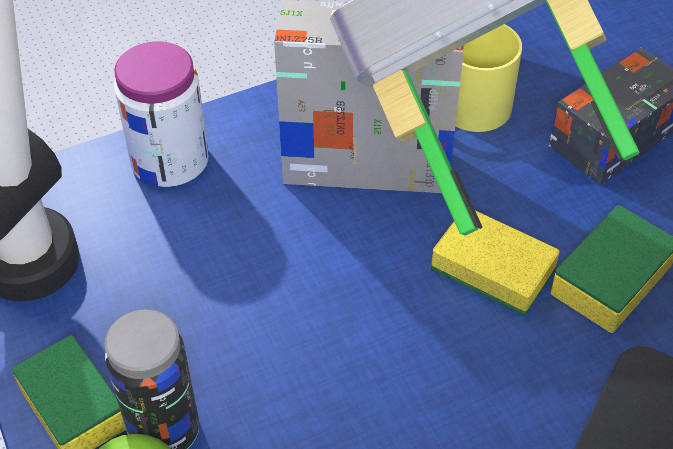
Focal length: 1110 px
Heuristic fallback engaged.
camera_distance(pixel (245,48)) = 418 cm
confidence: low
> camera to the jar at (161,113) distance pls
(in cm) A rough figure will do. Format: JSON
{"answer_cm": 104}
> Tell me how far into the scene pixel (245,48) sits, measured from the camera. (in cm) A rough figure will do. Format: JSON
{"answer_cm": 229}
